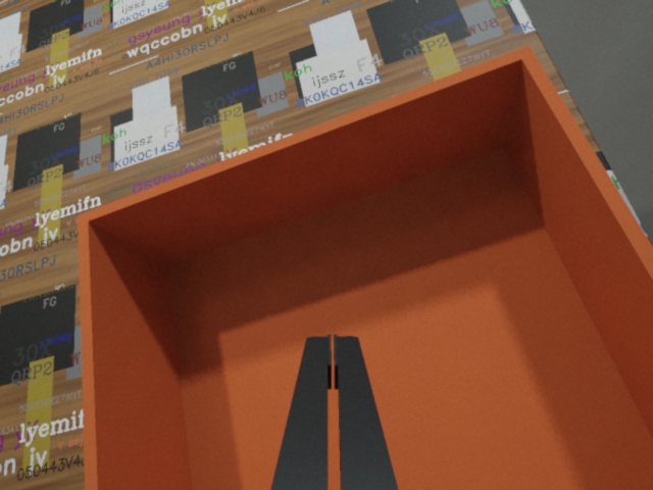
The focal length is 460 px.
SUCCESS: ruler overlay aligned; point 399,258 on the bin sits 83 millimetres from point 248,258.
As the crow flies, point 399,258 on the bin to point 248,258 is 83 millimetres.
